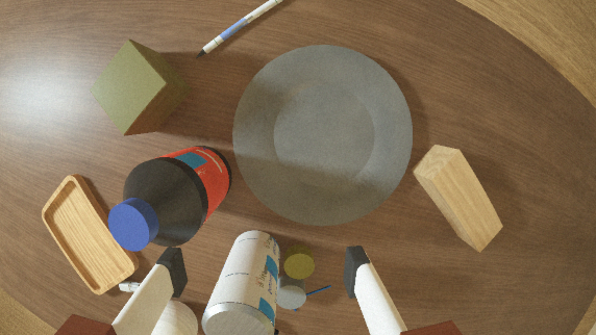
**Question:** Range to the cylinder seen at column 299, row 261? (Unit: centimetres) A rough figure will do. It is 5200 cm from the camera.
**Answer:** About 27 cm, going by the photo. Is 5200 cm a typo?

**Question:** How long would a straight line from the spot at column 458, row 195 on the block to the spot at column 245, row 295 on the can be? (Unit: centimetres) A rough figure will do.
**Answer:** 22 cm

